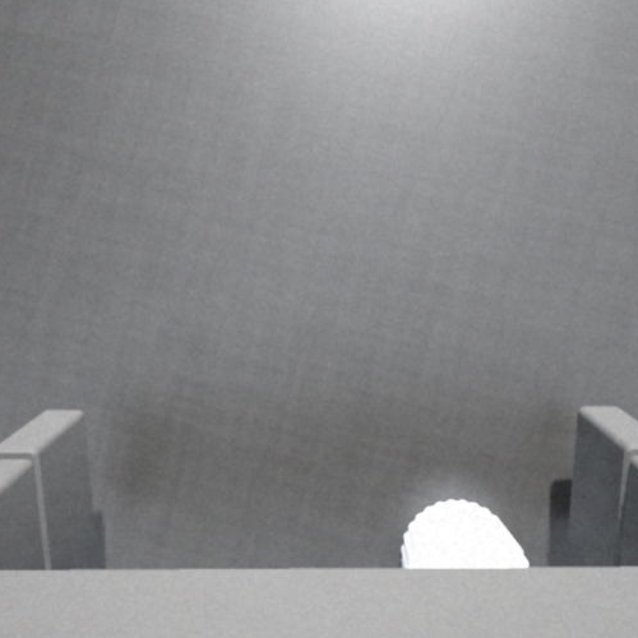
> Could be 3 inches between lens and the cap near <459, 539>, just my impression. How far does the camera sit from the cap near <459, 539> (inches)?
4 inches
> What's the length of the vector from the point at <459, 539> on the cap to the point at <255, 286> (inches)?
2.4 inches
